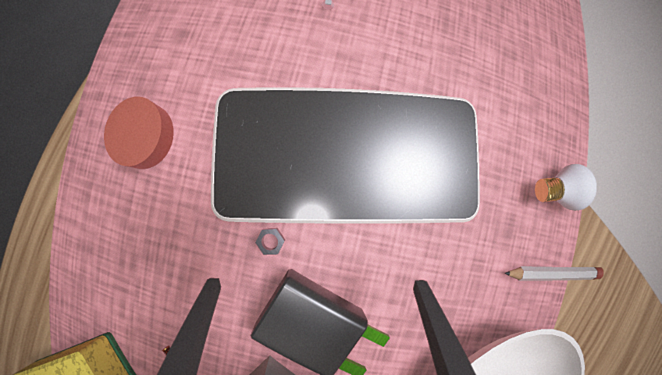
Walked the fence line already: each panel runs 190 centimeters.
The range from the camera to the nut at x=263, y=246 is 15.7 centimeters.
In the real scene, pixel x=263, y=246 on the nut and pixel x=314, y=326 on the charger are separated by 4.7 centimeters, point to point.
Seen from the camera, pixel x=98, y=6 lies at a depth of 36.6 centimeters.
